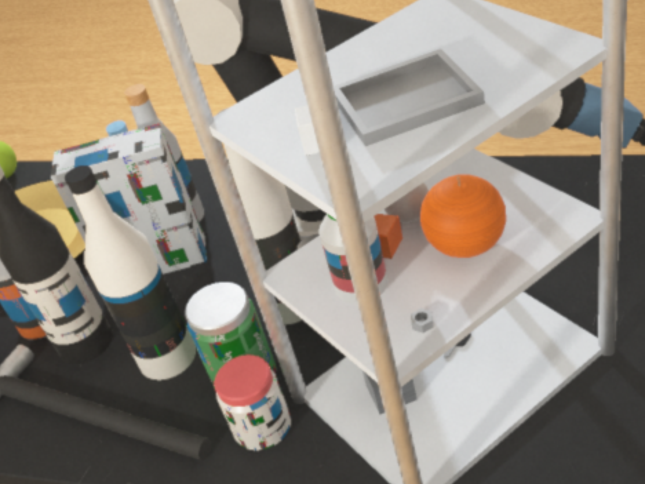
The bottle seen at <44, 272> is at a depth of 1.021 m.
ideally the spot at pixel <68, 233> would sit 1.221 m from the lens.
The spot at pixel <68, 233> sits 1.342 m from the camera.
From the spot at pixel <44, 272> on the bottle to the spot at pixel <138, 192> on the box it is 0.174 m.
